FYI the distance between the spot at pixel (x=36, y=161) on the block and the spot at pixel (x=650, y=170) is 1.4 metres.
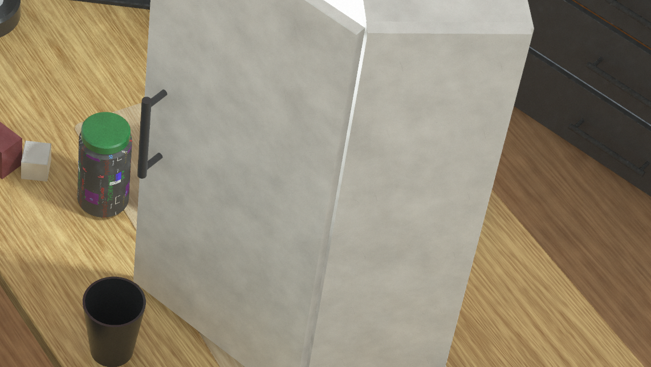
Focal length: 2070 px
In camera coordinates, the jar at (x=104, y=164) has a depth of 2.43 metres.
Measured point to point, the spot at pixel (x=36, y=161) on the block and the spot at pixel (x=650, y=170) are 1.4 metres apart.
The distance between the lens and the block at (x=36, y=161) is 2.52 metres.
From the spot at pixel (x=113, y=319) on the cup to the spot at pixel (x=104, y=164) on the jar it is 0.18 metres.
